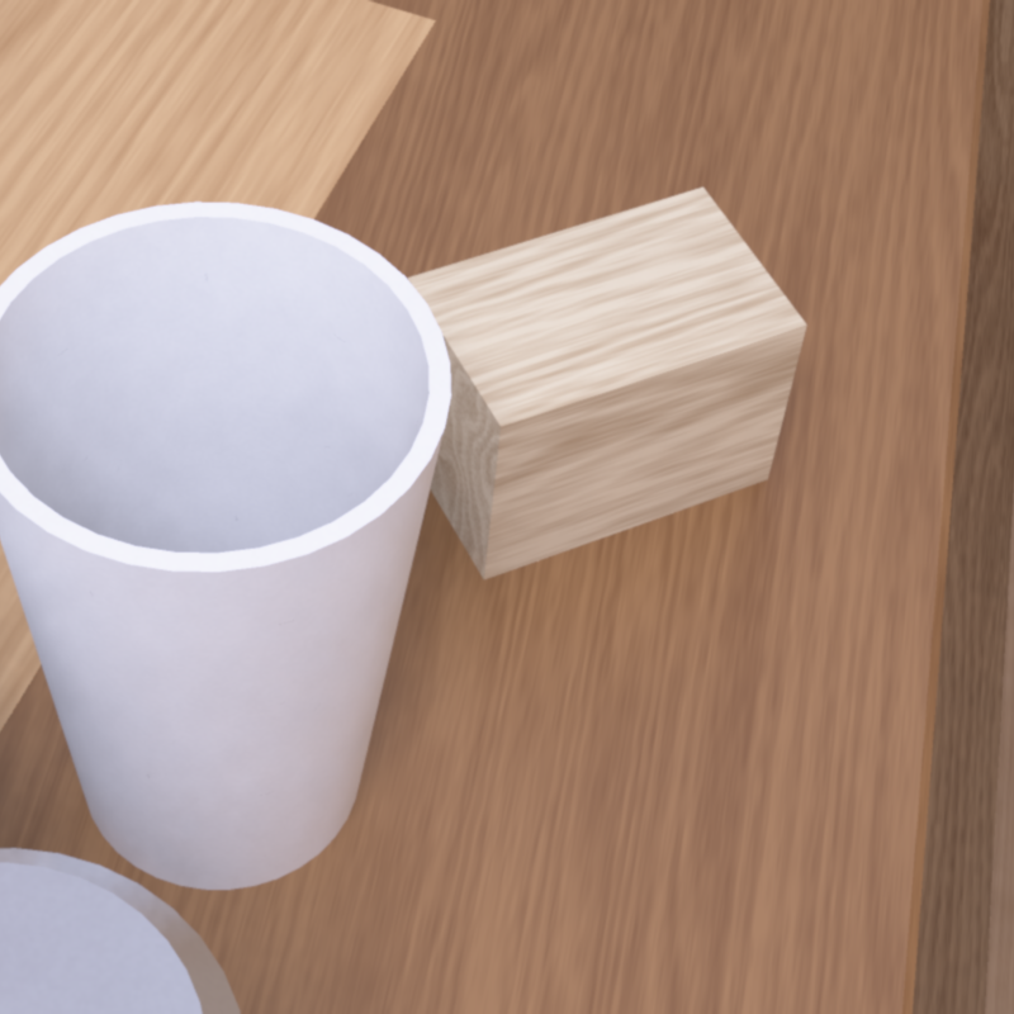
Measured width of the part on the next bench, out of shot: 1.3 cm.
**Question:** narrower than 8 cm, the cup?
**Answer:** Yes

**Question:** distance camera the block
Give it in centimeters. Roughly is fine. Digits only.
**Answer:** 41

